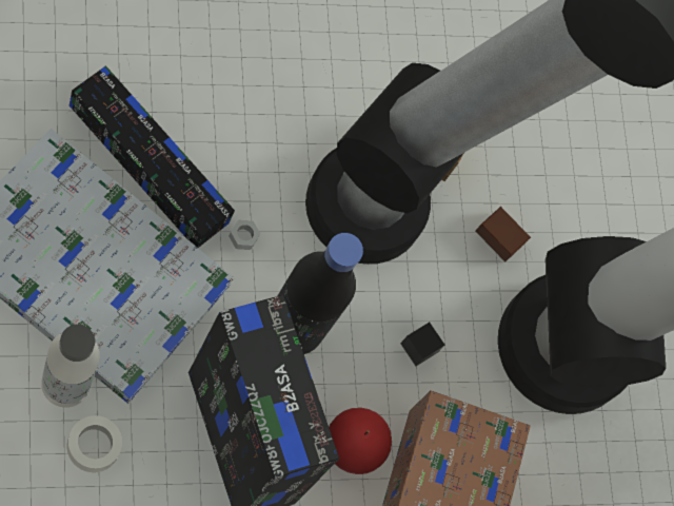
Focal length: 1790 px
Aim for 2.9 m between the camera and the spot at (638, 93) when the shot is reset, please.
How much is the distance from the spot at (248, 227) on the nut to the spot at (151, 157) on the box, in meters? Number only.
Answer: 0.12
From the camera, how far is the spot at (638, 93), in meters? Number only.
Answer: 1.91
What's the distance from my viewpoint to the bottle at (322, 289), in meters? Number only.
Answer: 1.58
